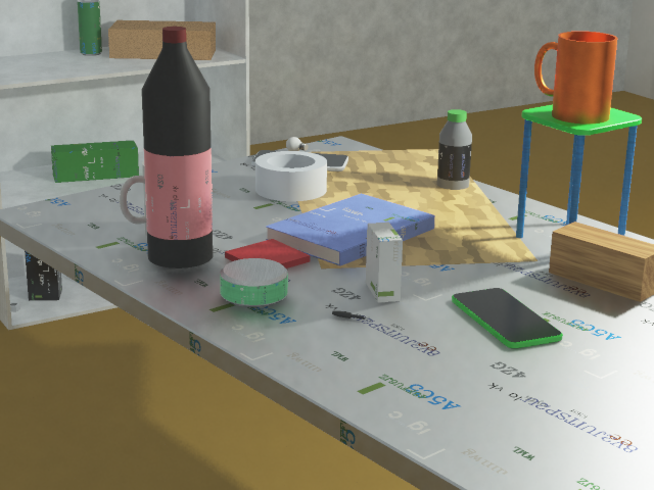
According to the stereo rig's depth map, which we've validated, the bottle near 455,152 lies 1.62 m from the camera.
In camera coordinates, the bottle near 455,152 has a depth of 1.62 m.
